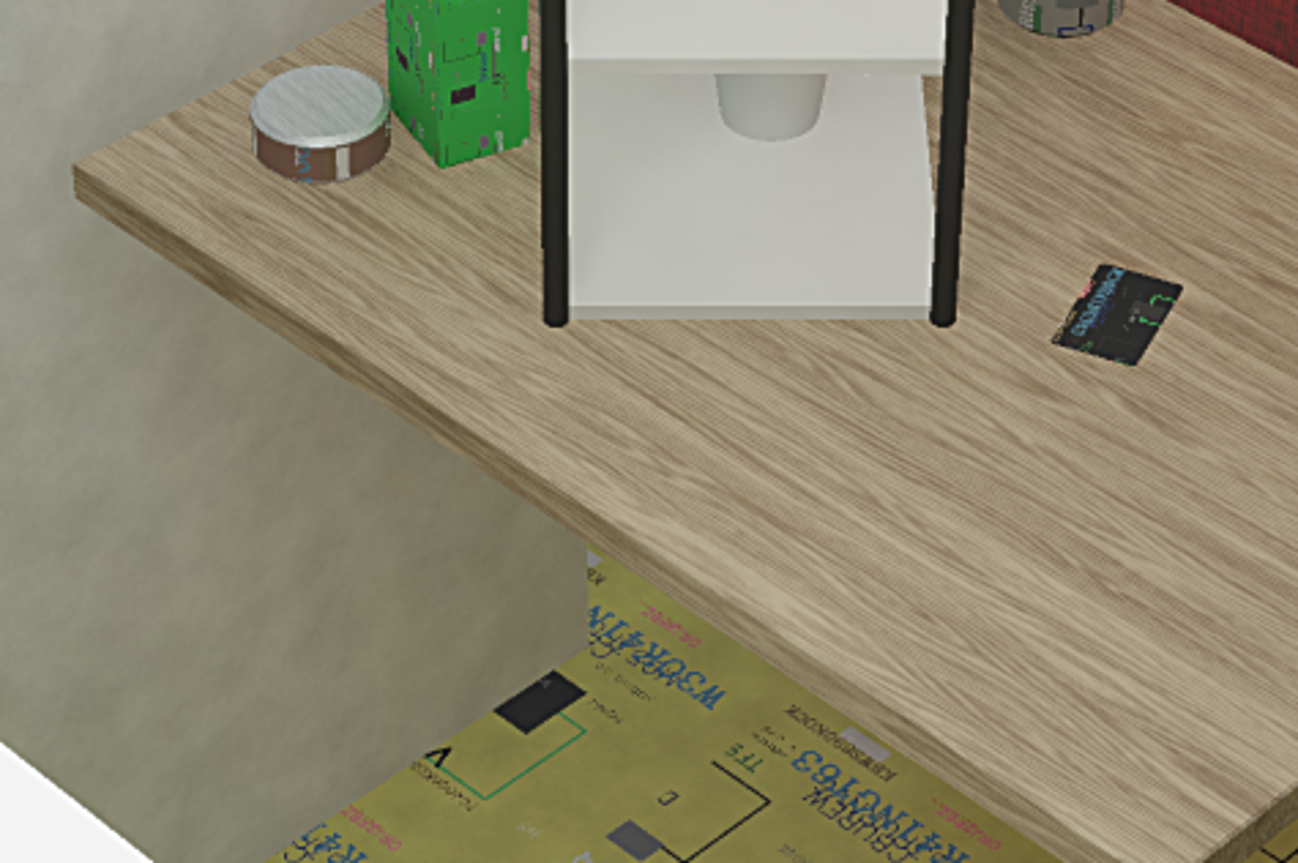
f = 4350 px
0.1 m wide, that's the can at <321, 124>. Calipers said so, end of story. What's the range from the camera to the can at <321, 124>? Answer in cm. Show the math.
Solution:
Real size ≈ 10.0 cm (given)
Endpoints: (252, 124), (389, 124)
Apparent size = 389 − 252 = 137 px
Depth = focal length × real size ÷ apparent size = 4350 × 10.0 ÷ 137 = 317.5 cm
